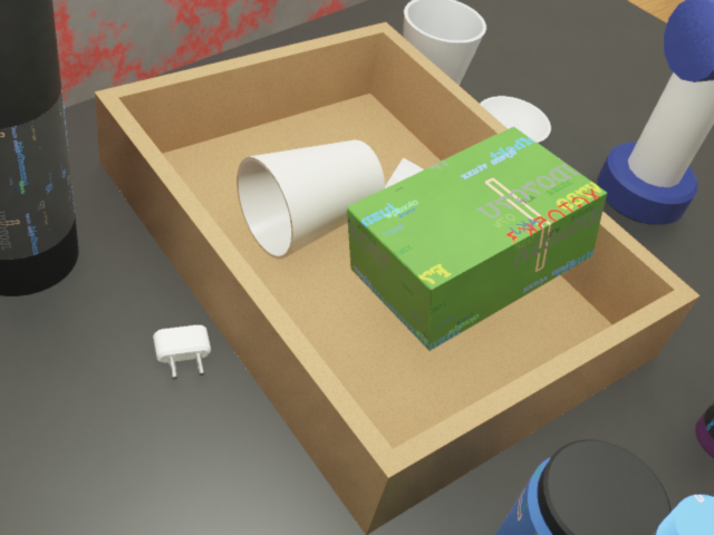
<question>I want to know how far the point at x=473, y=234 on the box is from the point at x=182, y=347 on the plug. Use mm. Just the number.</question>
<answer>220</answer>
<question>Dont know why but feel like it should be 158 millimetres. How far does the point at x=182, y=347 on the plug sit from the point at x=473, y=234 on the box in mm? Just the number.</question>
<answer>220</answer>
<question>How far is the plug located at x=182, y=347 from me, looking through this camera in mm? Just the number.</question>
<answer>598</answer>
